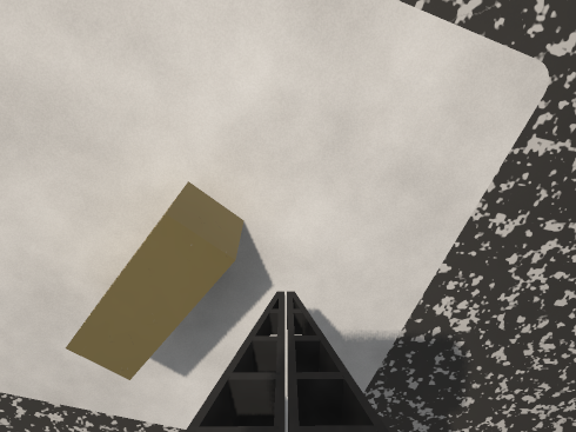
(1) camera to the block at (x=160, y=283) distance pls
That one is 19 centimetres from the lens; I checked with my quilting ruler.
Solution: 19 centimetres.
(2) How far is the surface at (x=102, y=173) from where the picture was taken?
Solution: About 21.4 centimetres.
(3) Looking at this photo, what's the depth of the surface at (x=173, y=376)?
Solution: About 28.4 centimetres.
